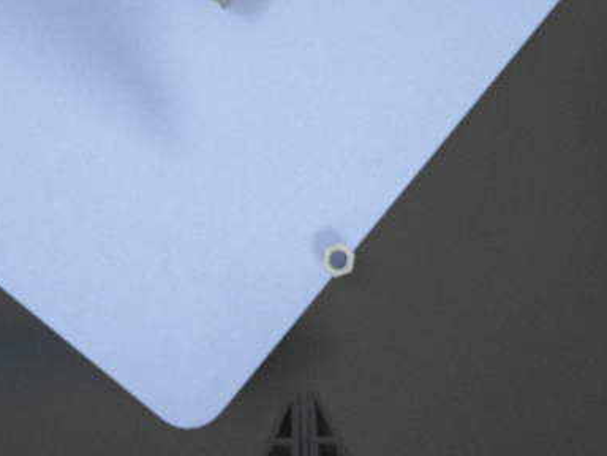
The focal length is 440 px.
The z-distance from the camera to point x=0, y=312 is 18 cm.
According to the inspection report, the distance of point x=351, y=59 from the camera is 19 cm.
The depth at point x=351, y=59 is 19 cm.
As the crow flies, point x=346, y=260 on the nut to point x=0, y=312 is 14 cm.
